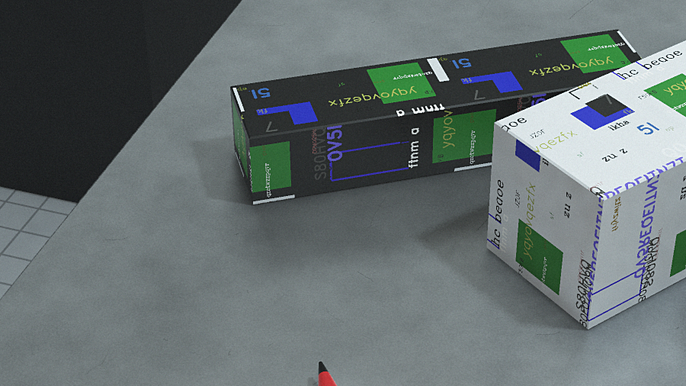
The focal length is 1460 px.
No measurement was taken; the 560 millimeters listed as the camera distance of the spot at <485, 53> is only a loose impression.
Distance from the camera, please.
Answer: 729 millimeters
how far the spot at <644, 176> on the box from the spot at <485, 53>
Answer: 159 millimeters
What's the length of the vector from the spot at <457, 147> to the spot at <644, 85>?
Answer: 102 millimeters
